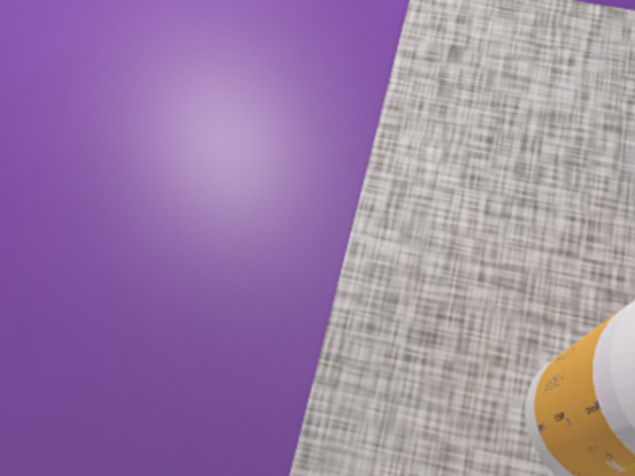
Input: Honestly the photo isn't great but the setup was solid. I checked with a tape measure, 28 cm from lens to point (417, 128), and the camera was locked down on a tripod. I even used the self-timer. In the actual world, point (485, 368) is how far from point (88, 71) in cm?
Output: 23.2 cm
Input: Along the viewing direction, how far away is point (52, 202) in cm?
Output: 27.6 cm
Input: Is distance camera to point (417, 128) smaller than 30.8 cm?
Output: yep
